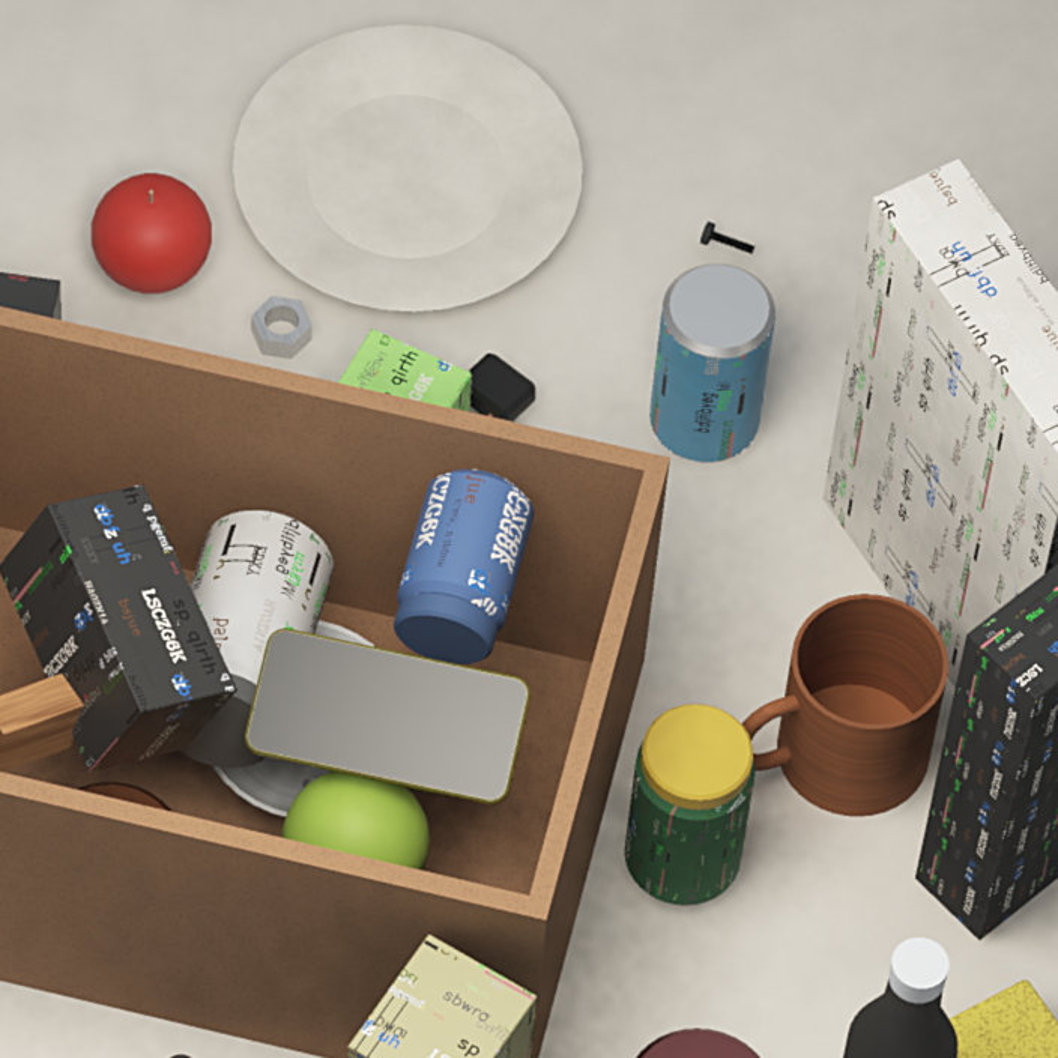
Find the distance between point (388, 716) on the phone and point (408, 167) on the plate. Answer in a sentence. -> That's roughly 49cm.
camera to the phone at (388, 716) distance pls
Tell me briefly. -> Depth: 341cm.
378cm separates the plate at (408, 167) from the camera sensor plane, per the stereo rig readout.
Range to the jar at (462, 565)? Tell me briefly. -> 338cm from the camera.
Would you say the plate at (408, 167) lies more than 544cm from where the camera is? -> No.
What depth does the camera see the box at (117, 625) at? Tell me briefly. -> 336cm from the camera.
